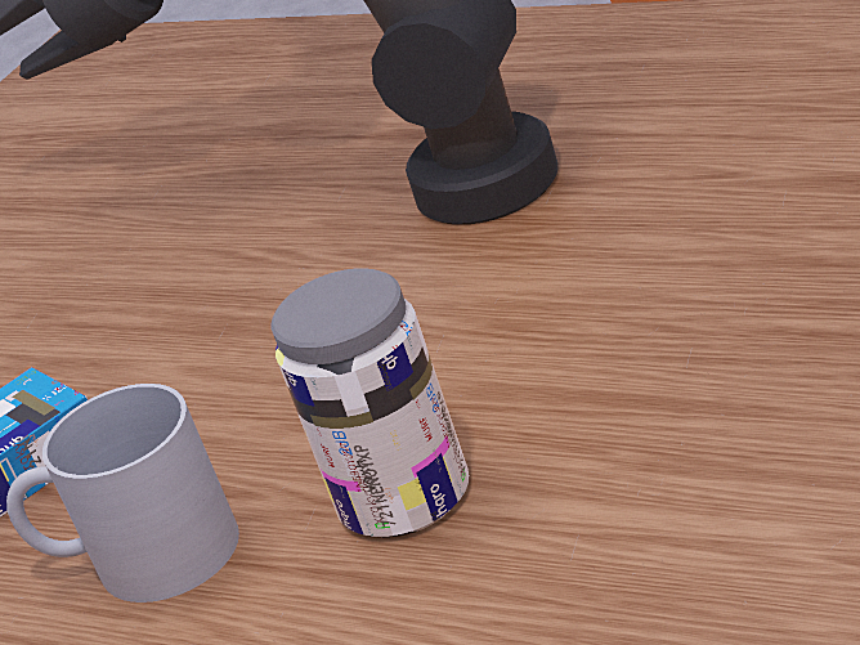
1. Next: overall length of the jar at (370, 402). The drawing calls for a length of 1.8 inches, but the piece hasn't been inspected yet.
6.2 inches
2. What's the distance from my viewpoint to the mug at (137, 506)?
46.5 inches
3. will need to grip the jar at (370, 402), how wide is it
3.2 inches
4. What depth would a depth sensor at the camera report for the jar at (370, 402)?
45 inches
